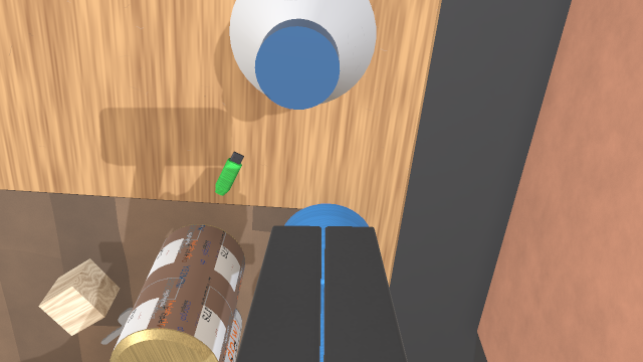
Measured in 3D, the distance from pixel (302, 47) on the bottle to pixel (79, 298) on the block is 0.311 m.
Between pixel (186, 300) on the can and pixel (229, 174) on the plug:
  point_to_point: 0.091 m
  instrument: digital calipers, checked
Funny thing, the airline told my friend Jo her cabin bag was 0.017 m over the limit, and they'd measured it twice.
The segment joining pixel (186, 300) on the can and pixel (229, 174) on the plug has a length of 0.091 m.
